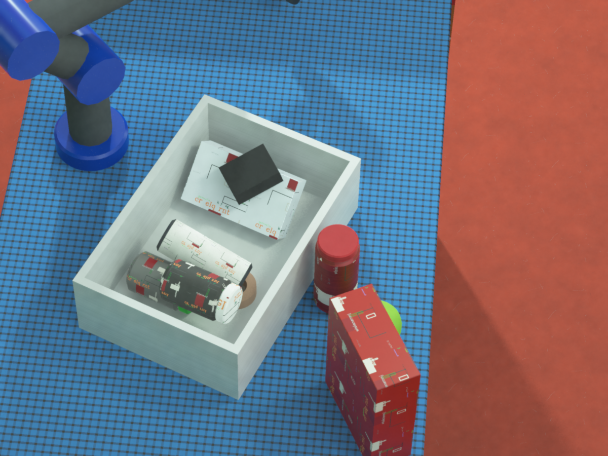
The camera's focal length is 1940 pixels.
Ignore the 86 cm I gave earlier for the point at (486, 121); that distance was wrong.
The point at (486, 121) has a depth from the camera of 405 cm.
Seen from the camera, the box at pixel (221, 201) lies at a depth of 287 cm.
